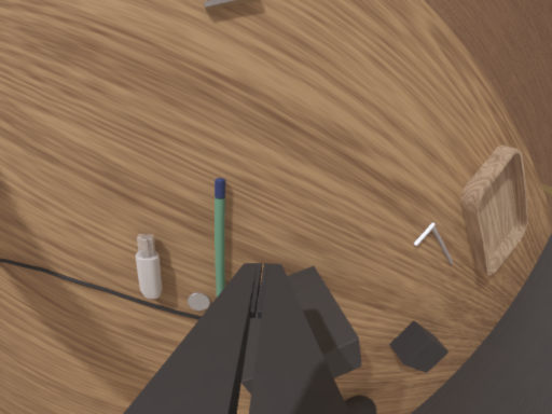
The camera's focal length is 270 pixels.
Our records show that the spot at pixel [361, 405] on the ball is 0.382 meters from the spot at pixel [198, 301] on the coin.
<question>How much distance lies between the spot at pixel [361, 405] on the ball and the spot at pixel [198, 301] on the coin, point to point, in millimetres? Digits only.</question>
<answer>382</answer>
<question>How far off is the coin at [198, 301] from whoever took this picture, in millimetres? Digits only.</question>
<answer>272</answer>
